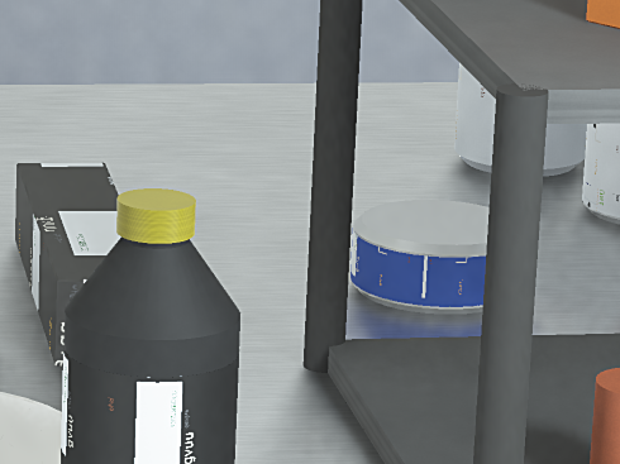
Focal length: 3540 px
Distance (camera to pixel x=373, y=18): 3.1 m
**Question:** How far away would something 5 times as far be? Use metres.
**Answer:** 15.5 m

